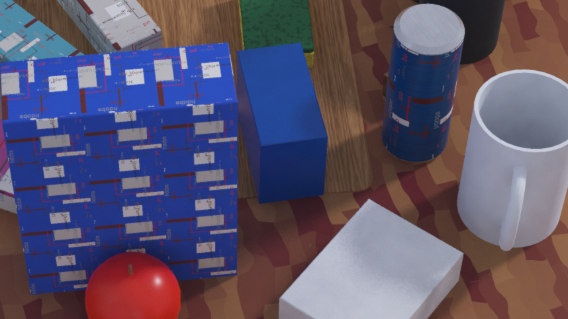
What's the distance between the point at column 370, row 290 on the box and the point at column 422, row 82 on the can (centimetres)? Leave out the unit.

17

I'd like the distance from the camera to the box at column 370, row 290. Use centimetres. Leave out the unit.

116

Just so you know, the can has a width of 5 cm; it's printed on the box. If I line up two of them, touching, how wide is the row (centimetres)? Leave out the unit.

10

